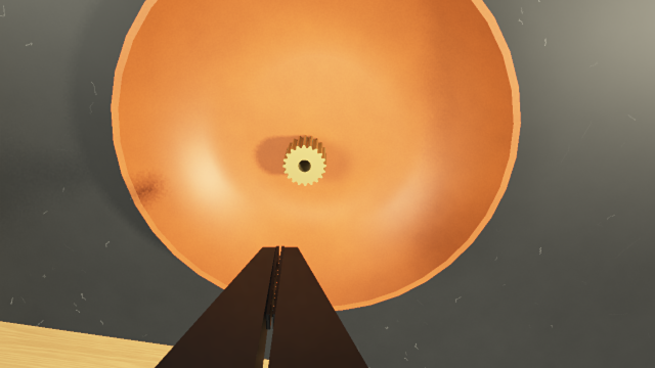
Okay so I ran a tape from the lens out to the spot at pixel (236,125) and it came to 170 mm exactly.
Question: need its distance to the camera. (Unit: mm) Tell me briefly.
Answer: The answer is 170 mm.

